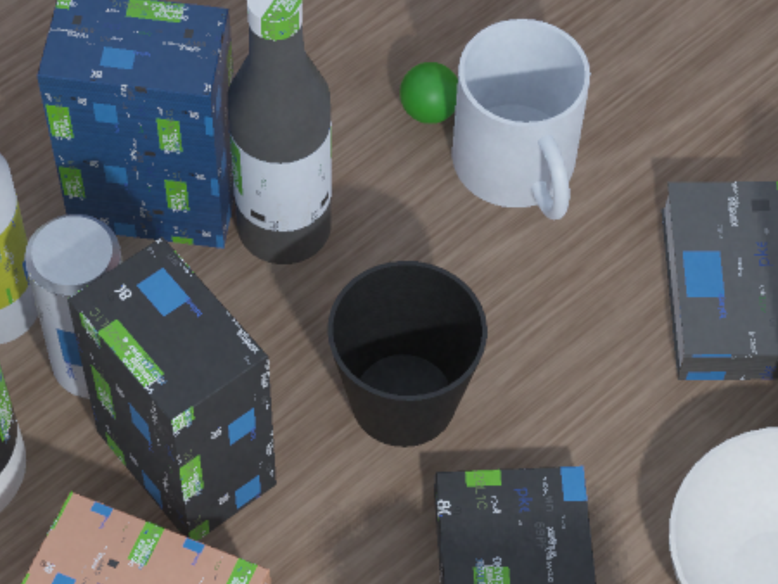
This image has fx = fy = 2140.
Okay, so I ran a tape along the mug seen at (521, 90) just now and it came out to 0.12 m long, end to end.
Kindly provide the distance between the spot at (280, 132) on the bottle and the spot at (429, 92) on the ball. 0.18 m
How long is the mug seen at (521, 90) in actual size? 0.12 m
